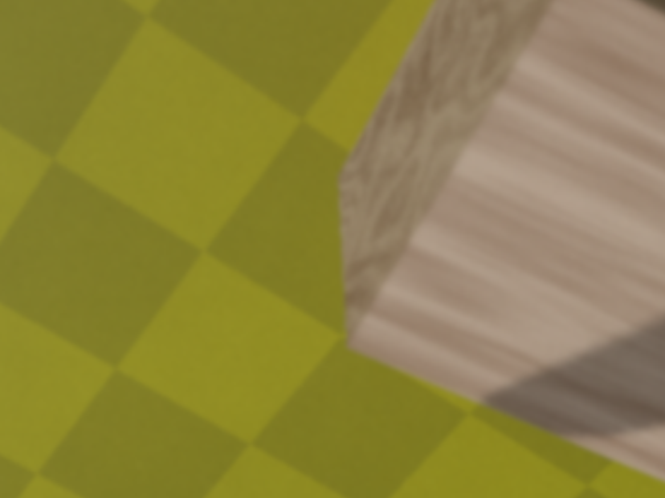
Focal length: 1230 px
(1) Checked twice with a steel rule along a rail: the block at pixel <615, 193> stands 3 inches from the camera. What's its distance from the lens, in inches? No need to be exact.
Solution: 3 inches
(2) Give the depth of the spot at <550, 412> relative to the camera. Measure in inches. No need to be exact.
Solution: 3 inches
